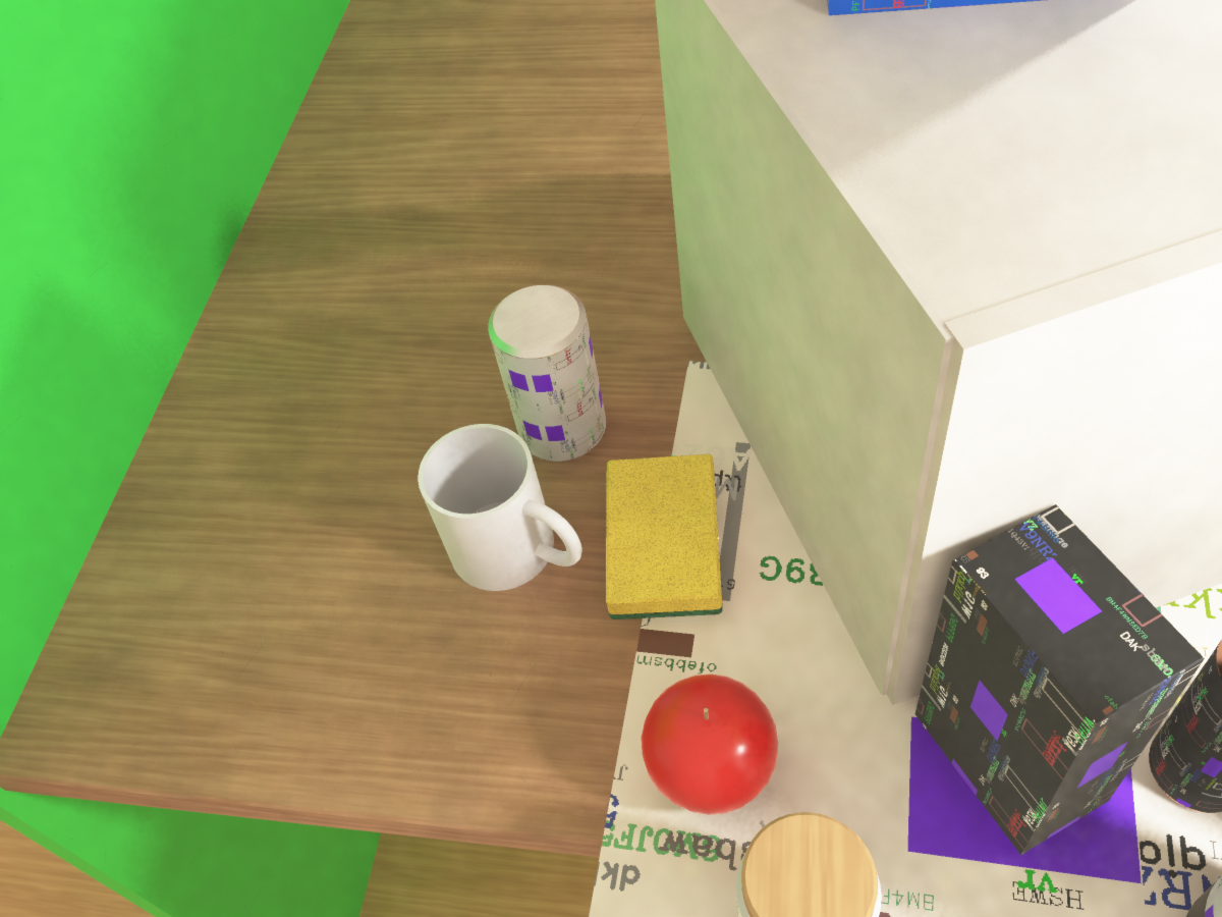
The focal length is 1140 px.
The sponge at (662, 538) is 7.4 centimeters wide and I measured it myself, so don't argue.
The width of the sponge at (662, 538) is 7.4 centimeters.
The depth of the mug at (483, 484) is 80.1 centimeters.
